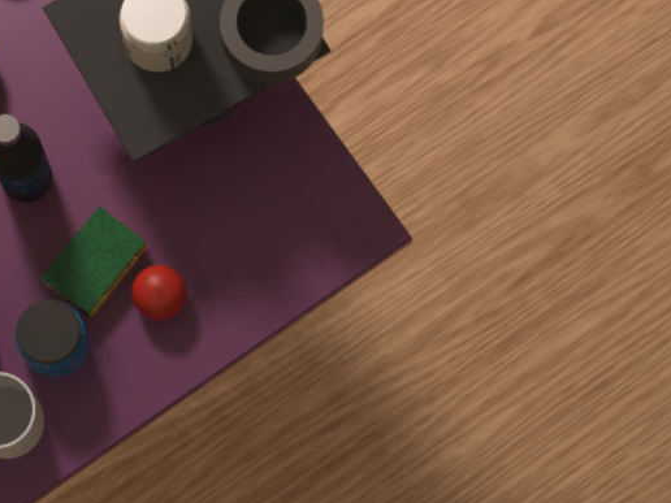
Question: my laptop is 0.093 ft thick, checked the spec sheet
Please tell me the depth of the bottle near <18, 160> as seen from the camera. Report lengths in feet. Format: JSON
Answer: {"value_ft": 8.1}

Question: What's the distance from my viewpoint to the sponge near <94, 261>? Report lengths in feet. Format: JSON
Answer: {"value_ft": 8.5}

